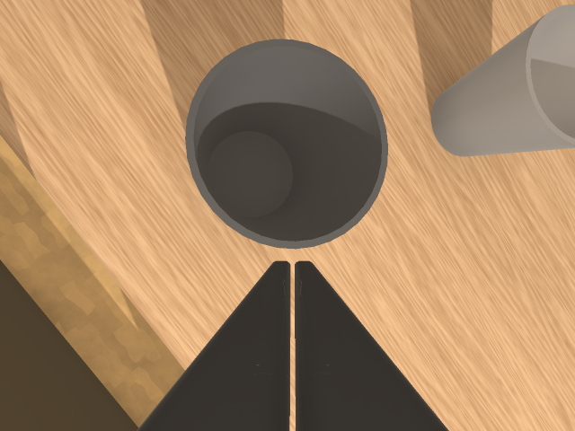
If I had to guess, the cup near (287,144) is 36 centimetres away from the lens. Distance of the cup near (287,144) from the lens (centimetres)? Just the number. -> 25
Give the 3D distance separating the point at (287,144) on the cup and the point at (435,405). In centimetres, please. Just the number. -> 20
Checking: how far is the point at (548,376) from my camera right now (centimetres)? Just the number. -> 31
